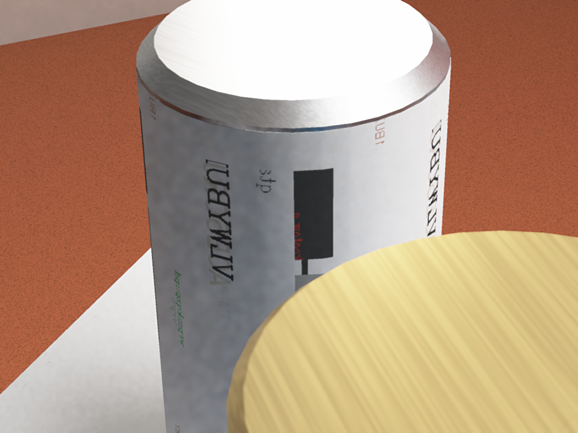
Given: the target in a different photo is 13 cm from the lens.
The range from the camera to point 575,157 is 299.3 cm.
